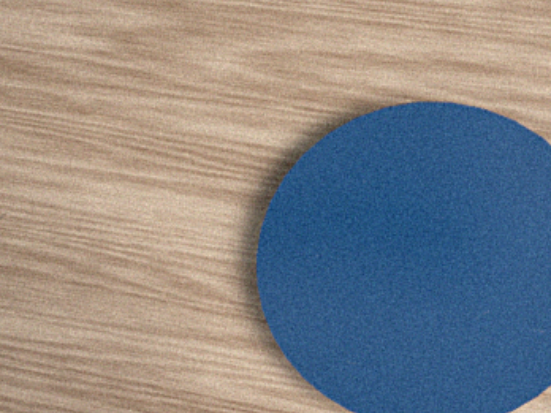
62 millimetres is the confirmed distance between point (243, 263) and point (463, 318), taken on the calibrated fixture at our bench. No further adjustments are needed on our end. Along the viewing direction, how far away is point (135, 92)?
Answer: 164 millimetres
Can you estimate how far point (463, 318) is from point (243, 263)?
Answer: 62 millimetres
